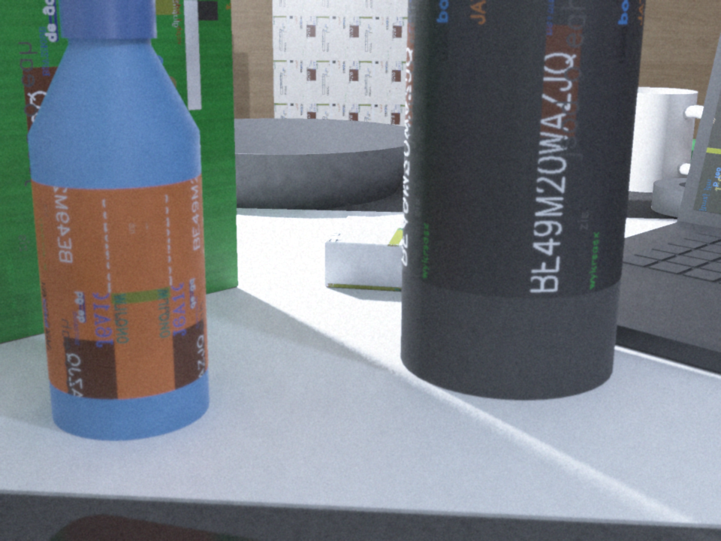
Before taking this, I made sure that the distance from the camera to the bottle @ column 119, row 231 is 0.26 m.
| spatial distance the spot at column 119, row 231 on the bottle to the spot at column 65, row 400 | 0.058 m |
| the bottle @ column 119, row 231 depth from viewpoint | 0.26 m |
